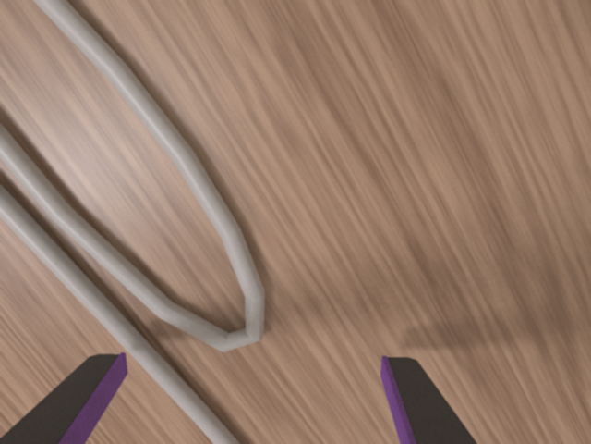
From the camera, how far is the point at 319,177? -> 10 cm
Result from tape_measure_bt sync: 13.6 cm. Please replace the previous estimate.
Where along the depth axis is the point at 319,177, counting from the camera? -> 13.6 cm
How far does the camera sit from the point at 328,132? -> 13.2 cm
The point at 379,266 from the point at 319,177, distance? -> 3.7 cm
